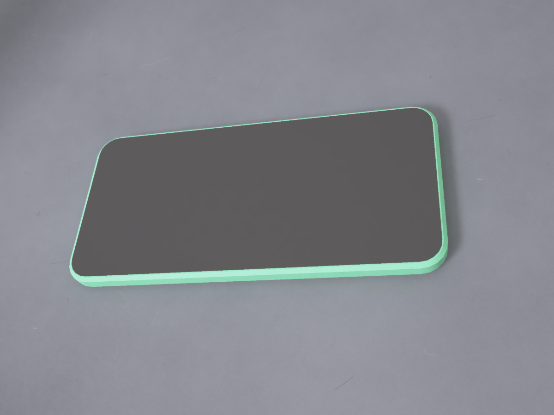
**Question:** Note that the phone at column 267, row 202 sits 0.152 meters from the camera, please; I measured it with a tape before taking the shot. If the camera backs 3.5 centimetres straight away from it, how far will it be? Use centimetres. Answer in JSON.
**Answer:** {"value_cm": 18.7}

